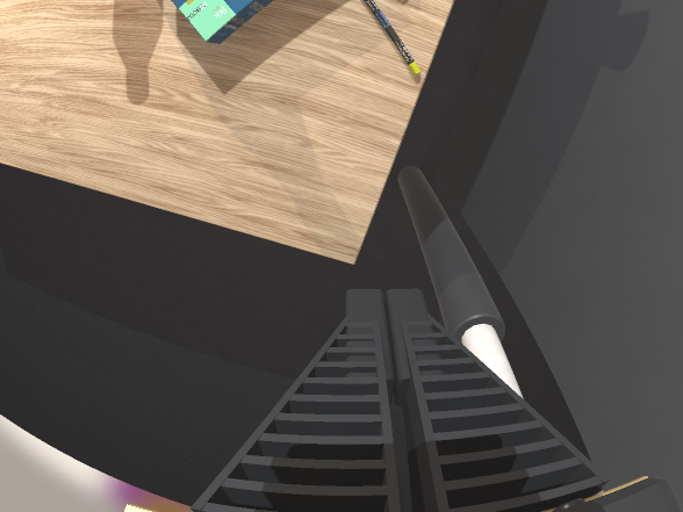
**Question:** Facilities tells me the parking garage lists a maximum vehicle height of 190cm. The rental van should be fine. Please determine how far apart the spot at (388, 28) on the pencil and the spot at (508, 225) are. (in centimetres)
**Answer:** Approx. 46.2cm.

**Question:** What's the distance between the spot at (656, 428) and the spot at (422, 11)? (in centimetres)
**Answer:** Approx. 49.4cm.

